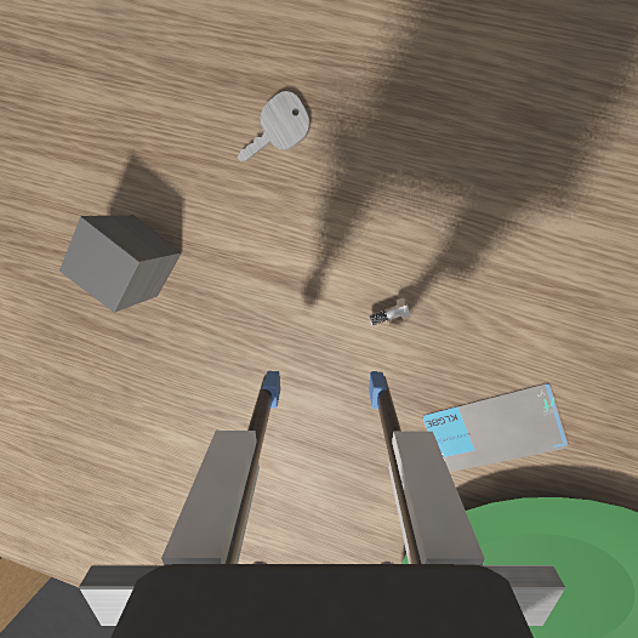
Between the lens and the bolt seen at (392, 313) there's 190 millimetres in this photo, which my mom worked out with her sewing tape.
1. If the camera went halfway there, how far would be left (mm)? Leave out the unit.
95
